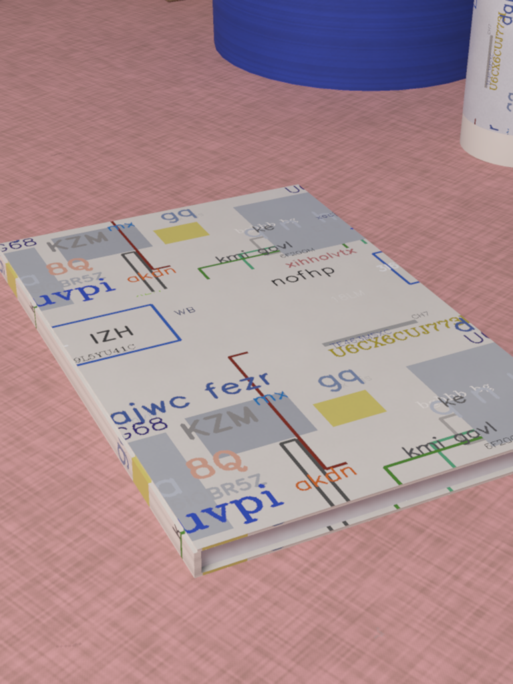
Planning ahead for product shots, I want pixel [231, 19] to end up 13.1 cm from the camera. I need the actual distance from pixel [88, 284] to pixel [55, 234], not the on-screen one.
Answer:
approx. 4.3 cm
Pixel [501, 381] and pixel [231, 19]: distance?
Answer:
approx. 33.9 cm
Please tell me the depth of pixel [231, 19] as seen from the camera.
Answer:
approx. 63.6 cm
